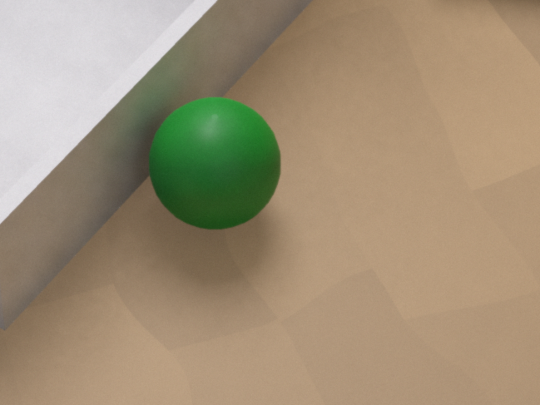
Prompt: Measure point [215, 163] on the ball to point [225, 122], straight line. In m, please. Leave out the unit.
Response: 0.013

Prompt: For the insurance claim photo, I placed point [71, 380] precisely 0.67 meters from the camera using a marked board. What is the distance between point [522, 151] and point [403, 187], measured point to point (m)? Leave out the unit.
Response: 0.041

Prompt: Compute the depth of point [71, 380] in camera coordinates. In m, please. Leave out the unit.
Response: 0.67

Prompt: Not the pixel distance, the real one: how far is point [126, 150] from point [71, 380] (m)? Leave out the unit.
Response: 0.076

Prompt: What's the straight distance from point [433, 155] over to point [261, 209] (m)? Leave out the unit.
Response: 0.065

